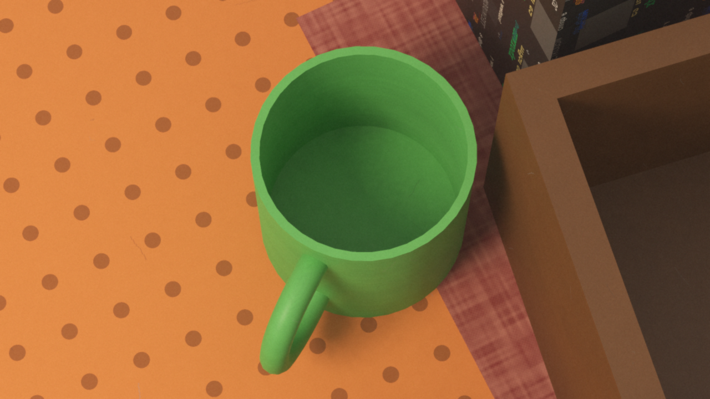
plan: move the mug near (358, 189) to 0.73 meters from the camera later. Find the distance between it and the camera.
~0.764 meters
